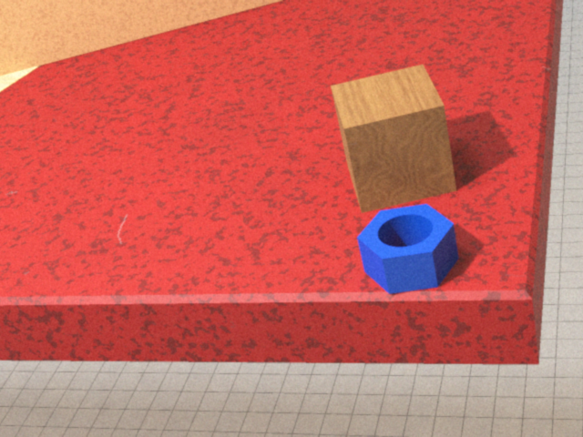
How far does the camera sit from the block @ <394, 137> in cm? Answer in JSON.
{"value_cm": 32.5}
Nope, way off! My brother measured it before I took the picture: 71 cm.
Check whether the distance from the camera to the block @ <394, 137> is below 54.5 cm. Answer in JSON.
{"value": false}
